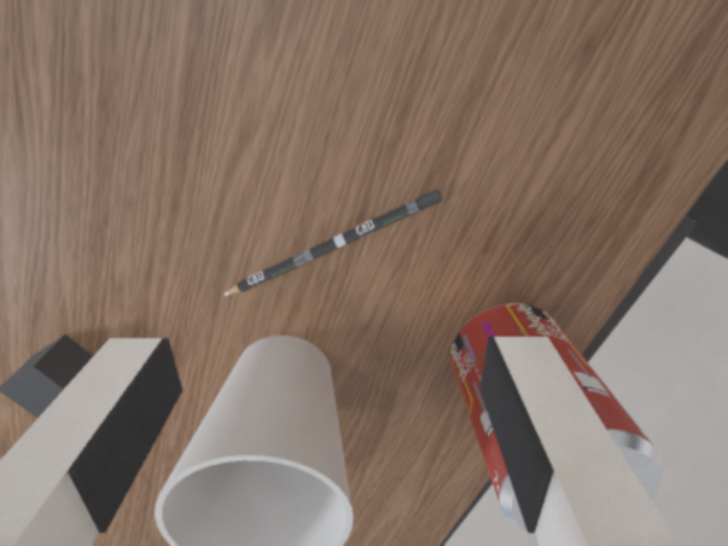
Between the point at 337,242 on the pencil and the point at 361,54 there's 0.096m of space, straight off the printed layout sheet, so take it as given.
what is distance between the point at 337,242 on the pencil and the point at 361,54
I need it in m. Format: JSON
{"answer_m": 0.096}
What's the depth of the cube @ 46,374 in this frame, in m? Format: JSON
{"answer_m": 0.242}
